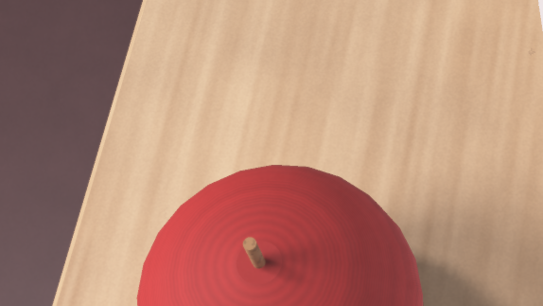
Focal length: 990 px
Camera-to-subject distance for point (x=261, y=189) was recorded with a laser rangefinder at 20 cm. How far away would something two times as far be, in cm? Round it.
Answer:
40 cm
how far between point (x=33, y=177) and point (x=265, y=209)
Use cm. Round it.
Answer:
About 102 cm
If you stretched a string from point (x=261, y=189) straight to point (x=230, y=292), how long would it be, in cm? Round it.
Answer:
About 2 cm
